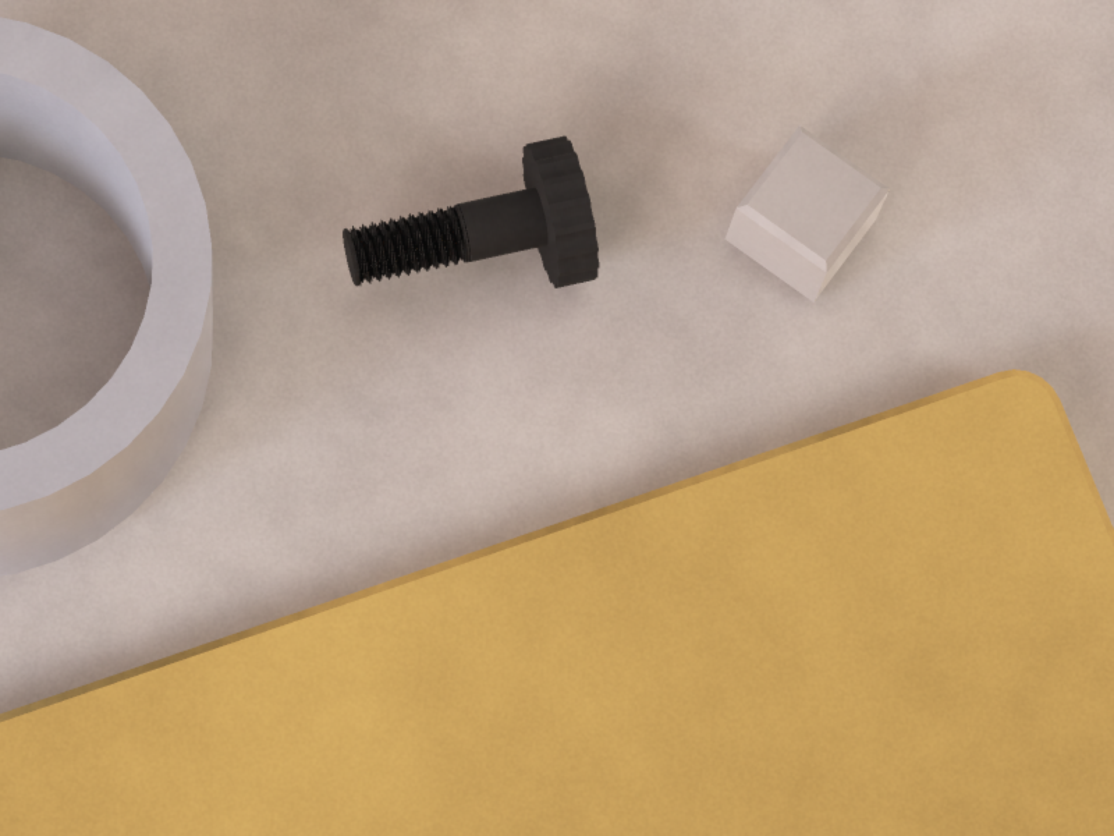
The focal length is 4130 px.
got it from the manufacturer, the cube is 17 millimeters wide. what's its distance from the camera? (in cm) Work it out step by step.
Actual size ≈ 1.7 cm (given)
Opposite edges: (759, 180), (853, 247)
Apparent size = √((853 − 759)² + (247 − 180)²) = 115 px
Distance = focal length × actual size ÷ apparent size = 4130 × 1.7 ÷ 115 = 61.1 cm
